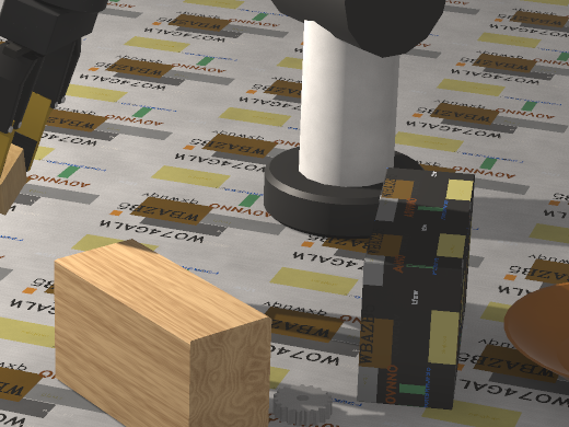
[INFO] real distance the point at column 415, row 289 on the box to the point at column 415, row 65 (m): 0.73
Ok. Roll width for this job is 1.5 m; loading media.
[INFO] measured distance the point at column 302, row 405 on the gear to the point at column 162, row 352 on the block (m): 0.12
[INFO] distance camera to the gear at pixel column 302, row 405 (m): 1.35
